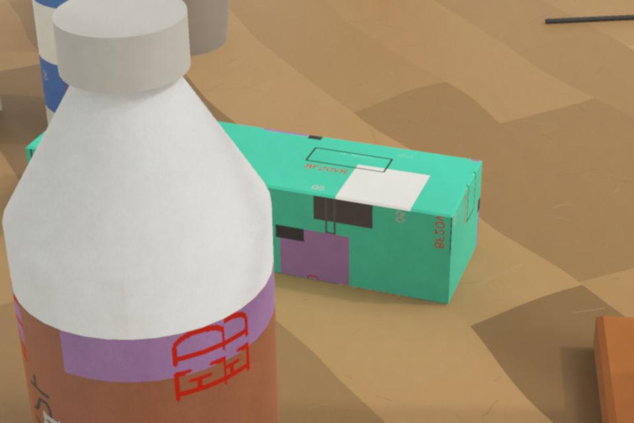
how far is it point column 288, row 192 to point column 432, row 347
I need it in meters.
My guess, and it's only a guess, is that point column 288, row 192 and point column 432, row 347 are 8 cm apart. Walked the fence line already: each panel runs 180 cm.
About 0.079 m.

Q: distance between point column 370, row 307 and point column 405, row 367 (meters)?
About 0.039 m.

